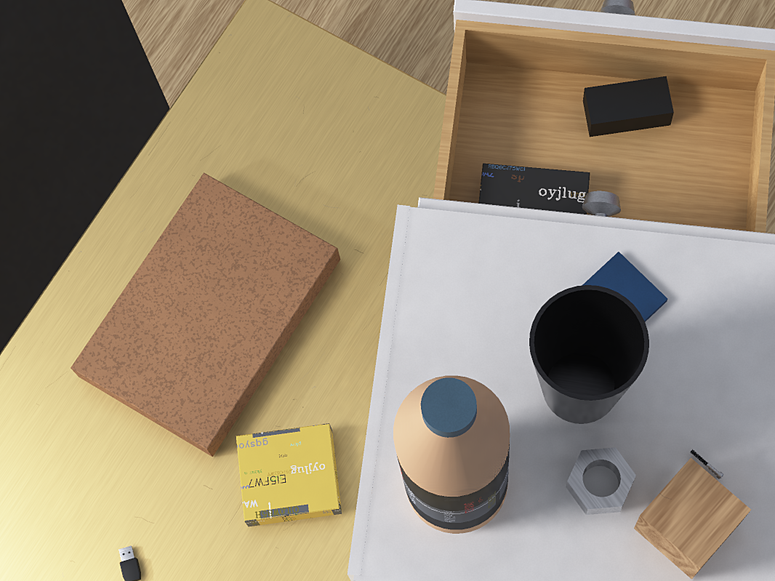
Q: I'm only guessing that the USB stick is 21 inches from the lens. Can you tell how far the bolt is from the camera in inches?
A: 43.9 inches.
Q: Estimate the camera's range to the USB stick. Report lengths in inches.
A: 60.7 inches.
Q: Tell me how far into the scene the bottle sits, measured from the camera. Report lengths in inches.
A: 37 inches.
